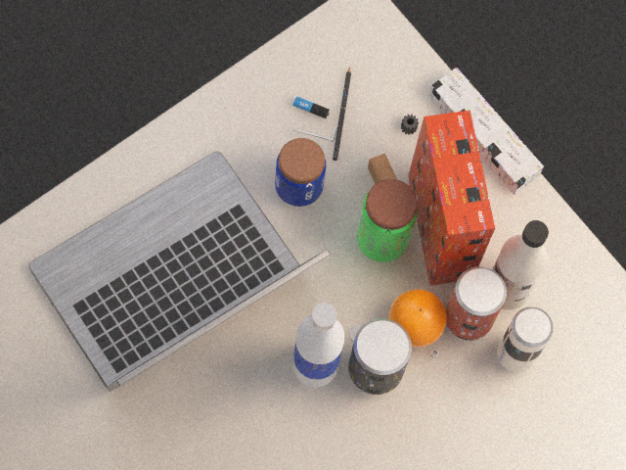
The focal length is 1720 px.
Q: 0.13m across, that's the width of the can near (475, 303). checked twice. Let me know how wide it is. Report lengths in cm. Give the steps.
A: Physical size = 13.0 cm, as given
There's nothing to calculate: the width is 13.0 cm.
